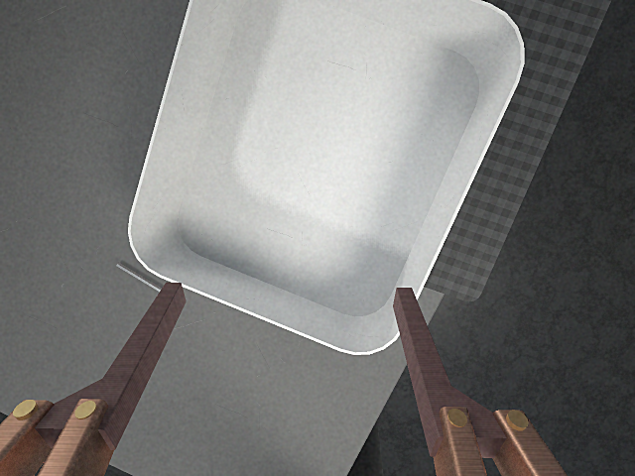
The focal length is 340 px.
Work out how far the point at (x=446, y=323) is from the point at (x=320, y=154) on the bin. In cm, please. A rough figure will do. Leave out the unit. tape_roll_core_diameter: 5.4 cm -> 100
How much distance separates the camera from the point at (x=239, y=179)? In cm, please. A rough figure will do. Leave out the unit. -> 34
